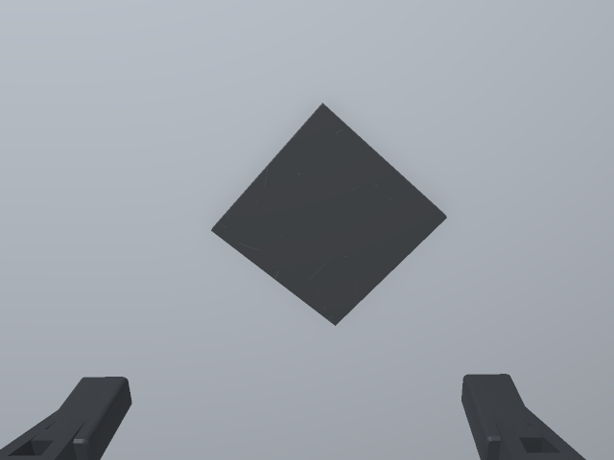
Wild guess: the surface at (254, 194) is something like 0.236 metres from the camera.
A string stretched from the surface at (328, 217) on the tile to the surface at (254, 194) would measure 0.036 metres.
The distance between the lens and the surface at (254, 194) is 0.248 metres.
